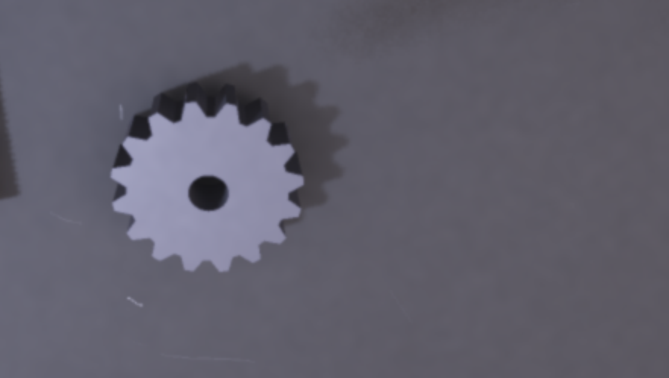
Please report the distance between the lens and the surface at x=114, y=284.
Approx. 9.3 in
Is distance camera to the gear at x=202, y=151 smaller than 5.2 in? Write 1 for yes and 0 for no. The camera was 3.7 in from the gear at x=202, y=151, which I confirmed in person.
1
